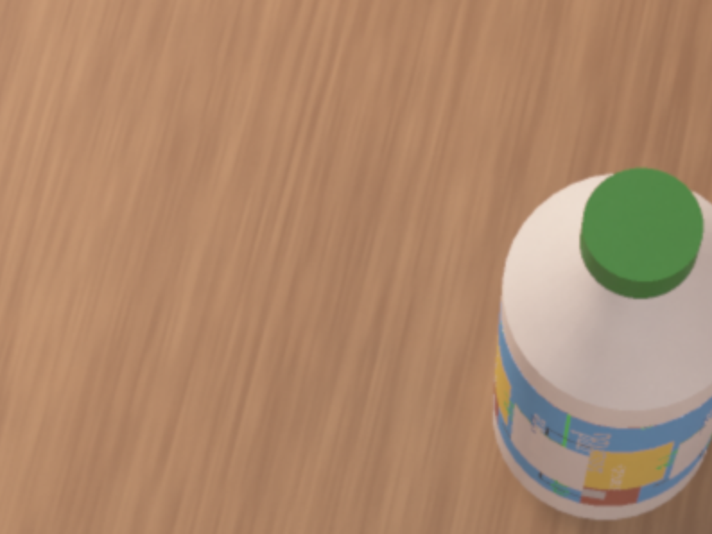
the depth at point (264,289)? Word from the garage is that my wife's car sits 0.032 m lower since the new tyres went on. Estimated at 0.824 m.
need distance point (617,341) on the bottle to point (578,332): They're about 0.011 m apart.
